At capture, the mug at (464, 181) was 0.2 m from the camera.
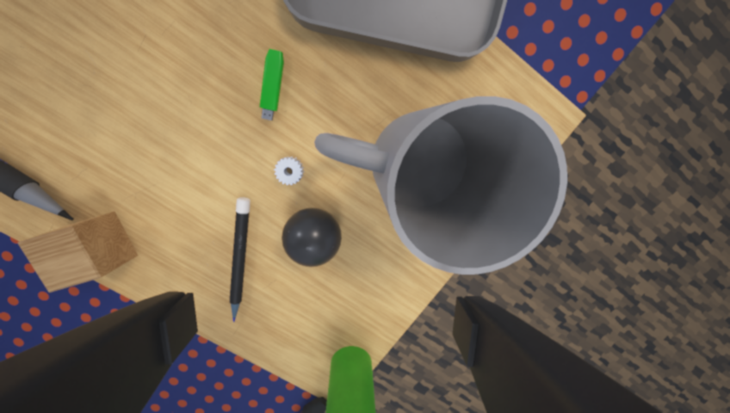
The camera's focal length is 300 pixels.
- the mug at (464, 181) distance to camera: 0.2 m
